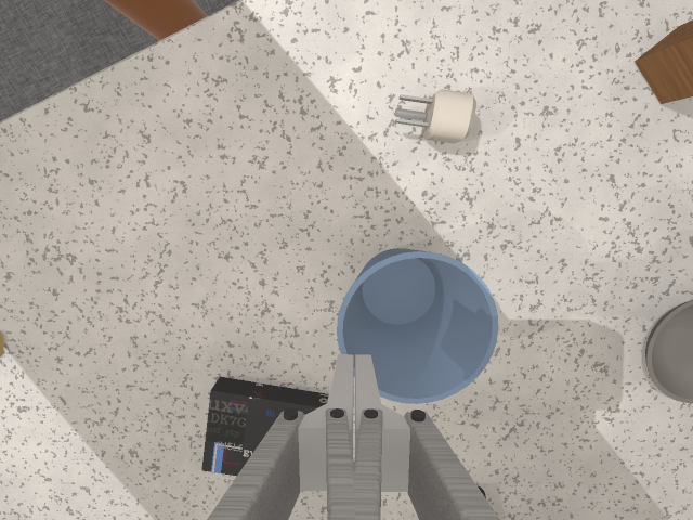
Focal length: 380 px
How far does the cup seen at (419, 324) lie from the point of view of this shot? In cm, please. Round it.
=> Roughly 26 centimetres.
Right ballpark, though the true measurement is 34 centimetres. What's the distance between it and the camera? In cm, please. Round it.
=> 34 centimetres.
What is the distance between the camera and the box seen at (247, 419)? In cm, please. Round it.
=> Roughly 35 centimetres.
